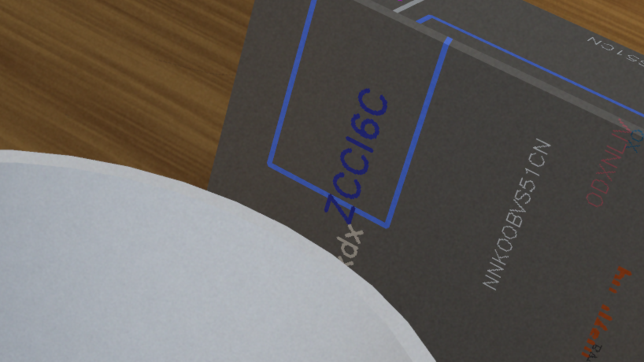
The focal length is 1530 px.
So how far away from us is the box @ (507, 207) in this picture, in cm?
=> Approx. 21.8 cm.
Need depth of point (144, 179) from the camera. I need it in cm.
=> Approx. 19.3 cm.
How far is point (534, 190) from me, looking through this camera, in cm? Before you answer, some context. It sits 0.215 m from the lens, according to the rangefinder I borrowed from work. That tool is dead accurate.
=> 21.5 cm.
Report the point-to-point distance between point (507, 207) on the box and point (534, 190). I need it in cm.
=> Approx. 0.5 cm.
